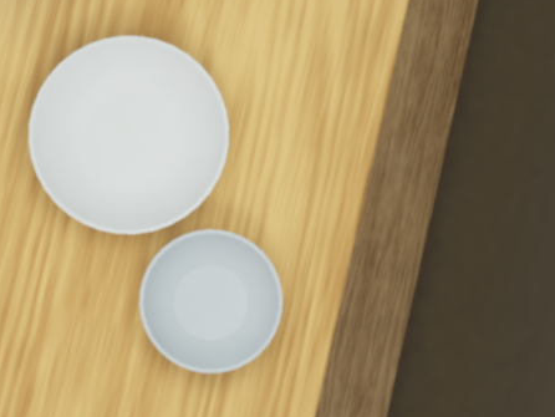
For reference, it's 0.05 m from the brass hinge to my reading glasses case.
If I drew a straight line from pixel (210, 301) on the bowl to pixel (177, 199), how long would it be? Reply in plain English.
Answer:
About 0.09 m.
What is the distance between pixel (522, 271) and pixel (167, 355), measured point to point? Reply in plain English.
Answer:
I get 0.35 m.
